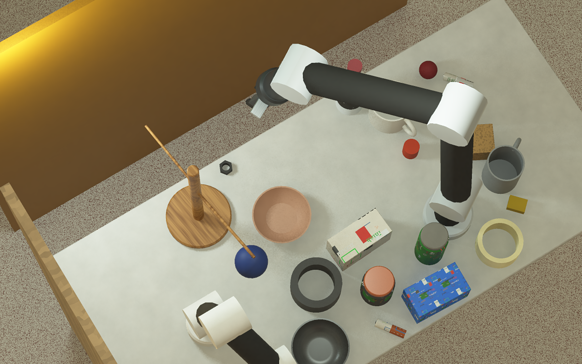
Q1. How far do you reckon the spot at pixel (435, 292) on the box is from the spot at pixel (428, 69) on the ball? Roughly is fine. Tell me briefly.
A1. It's about 0.5 m.

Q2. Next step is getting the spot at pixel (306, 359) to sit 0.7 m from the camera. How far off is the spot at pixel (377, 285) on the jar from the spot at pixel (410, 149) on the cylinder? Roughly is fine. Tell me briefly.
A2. The distance is about 0.3 m.

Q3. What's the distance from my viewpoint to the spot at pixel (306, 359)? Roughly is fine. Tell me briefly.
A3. 3.7 m.

